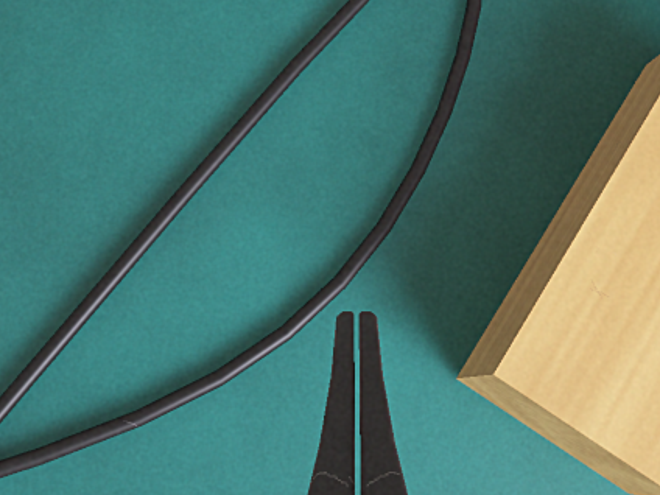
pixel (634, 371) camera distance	18.7 centimetres.
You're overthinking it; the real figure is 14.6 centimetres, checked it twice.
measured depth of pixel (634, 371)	14.6 centimetres.
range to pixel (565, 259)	14.7 centimetres.
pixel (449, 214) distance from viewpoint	16.9 centimetres.
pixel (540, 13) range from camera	17.7 centimetres.
